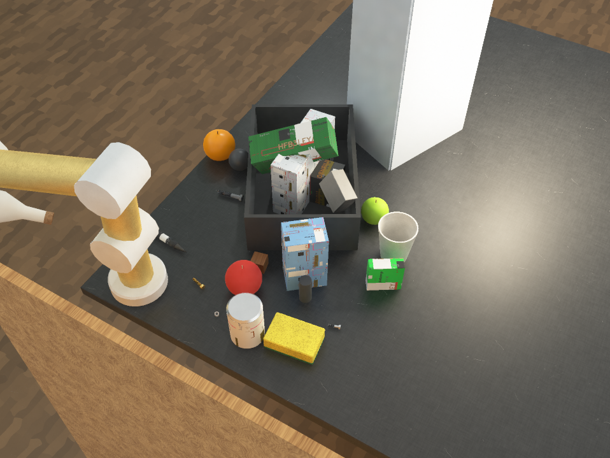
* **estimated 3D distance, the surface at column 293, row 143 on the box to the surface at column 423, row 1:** 0.42 m
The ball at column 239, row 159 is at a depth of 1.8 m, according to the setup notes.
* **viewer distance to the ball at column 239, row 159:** 1.8 m
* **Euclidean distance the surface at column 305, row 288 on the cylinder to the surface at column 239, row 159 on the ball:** 0.45 m
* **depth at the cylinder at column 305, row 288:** 1.54 m
